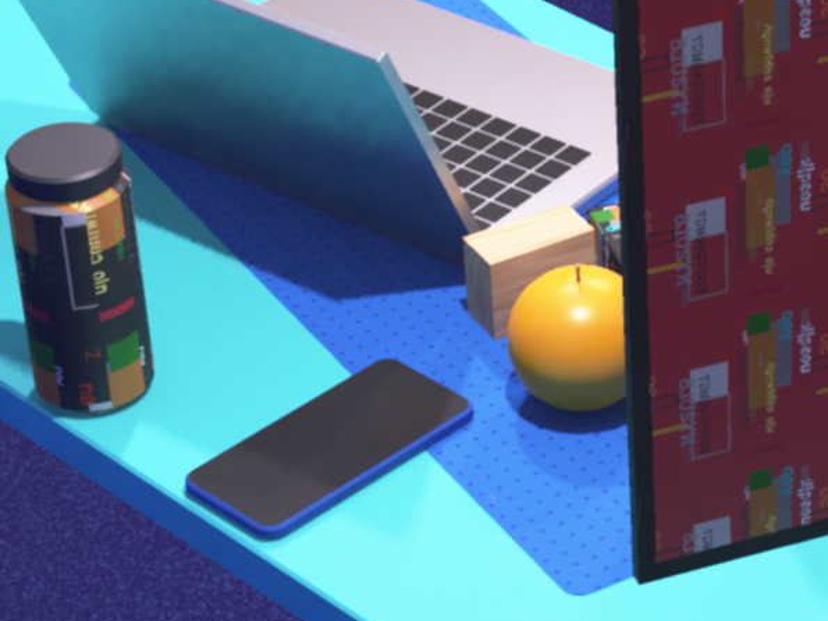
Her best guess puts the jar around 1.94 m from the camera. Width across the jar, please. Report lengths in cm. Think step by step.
Distance from the camera ≈ 186.4 cm
Edges: (19, 276), (140, 258)
Size in the image = √((140 - 19)² + (276 - 258)²) = 122 px
Focal length ≈ 3510 px
True size = distance from the camera · size in the image / focal length = 186.4 · 122 / 3510 = 6.5 cm
